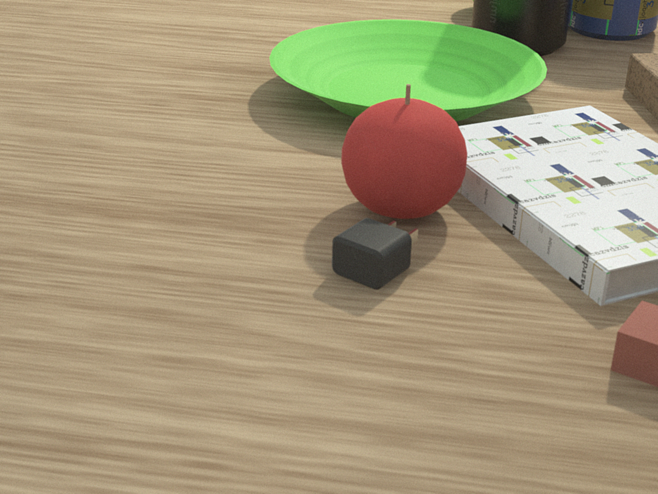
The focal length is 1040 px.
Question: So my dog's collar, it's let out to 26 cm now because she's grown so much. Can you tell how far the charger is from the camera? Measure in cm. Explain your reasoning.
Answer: True size ~ 3.8 cm
Endpoints: (333, 238), (409, 263)
Size in pixels = sqrt((409 - 333)**2 + (263 - 238)**2) = 80 px
Distance = focal length * true size / size in pixels = 1040 * 3.8 / 80 = 49.4 cm
